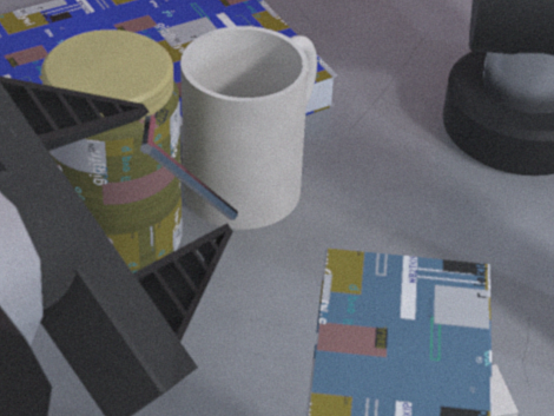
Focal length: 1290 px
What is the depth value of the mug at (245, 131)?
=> 69.5 centimeters from the camera.
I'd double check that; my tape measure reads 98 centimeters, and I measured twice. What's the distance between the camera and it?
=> The camera is 98 centimeters from the mug at (245, 131).
